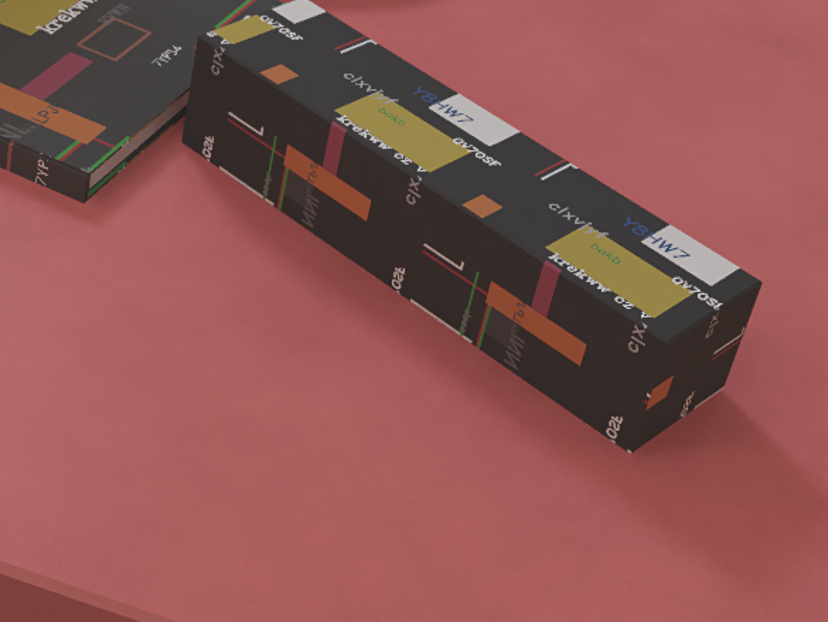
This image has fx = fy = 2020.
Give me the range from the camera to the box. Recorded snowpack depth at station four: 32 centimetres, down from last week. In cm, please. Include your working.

Real span ≈ 6.0 cm
Edges: (407, 298), (513, 127)
Span in the image = sqrt((513 - 407)^2 + (298 - 127)^2) = 201 px
Depth = focal length * real span / span in the image = 2020 * 6.0 / 201 = 60.3 cm
